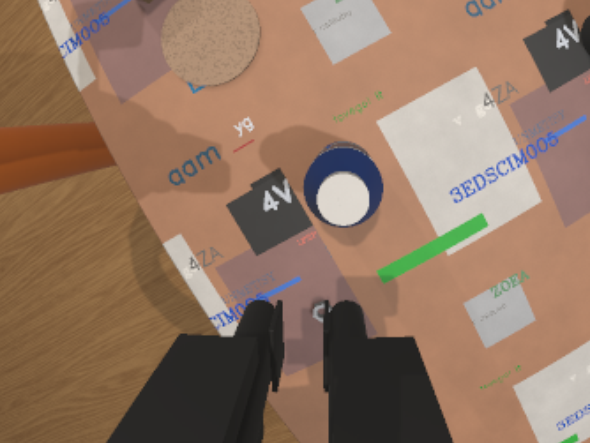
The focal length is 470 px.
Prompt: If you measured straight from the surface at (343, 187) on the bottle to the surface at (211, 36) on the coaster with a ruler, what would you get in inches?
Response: 8.2 in

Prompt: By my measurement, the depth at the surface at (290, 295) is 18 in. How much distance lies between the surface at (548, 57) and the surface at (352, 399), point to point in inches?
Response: 16.1 in

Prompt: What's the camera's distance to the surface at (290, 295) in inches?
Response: 18 in

